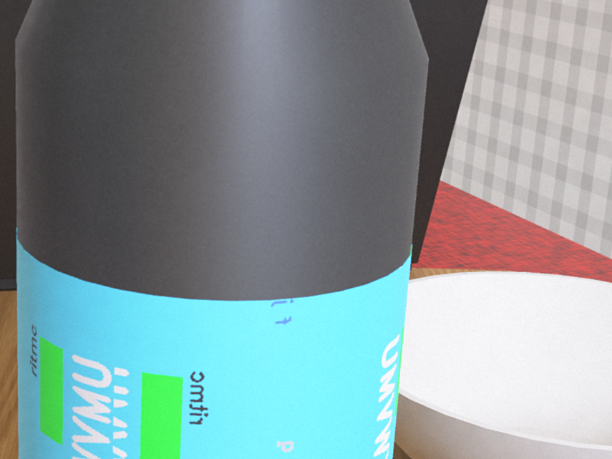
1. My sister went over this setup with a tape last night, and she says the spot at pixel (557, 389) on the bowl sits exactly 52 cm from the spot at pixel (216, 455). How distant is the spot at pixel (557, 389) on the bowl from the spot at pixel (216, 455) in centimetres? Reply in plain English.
52 cm
